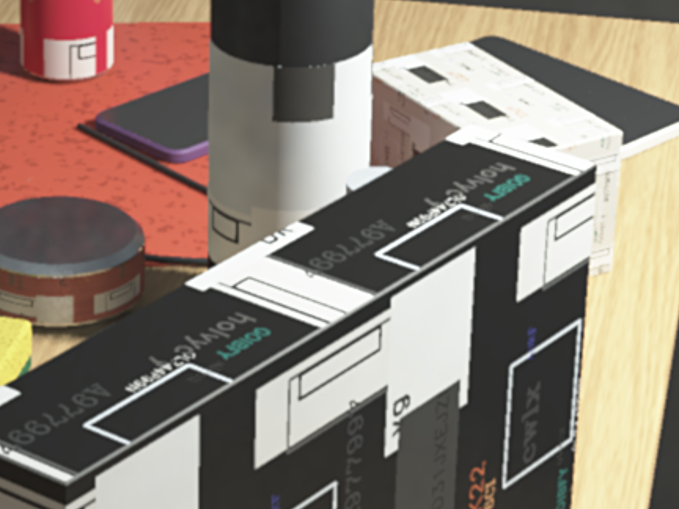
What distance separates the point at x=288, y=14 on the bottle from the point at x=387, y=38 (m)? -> Around 0.44 m.
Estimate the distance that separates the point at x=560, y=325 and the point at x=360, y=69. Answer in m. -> They're about 0.24 m apart.
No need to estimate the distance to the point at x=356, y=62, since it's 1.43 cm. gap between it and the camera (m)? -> Roughly 1.43 m. The 1.43 cm figure must have the wrong number or unit.
